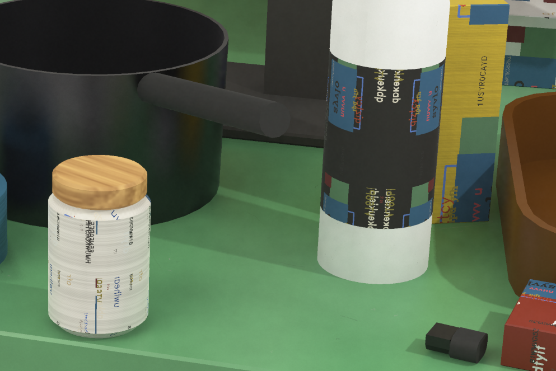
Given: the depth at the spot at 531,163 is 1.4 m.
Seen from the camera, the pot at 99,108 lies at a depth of 1.214 m.
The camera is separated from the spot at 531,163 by 1.4 m.
